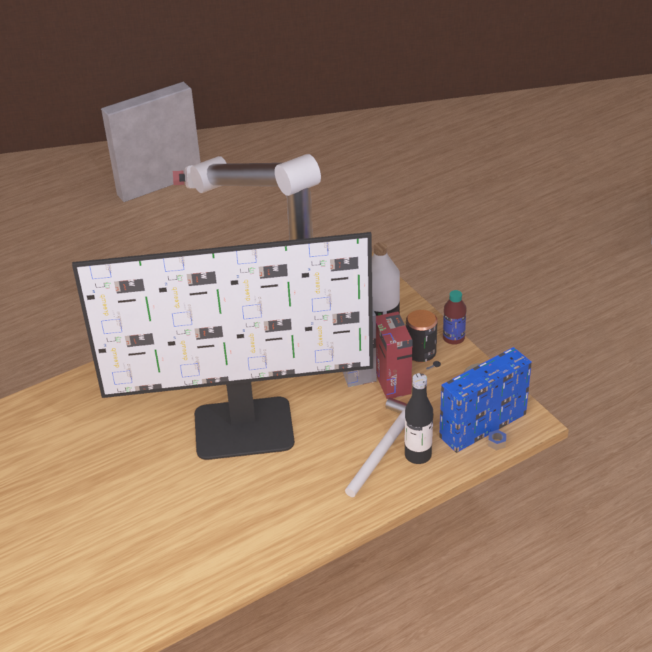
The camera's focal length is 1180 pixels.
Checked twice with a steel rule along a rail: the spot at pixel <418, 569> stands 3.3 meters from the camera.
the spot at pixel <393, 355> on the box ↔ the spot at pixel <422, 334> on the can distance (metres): 0.15
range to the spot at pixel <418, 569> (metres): 3.3
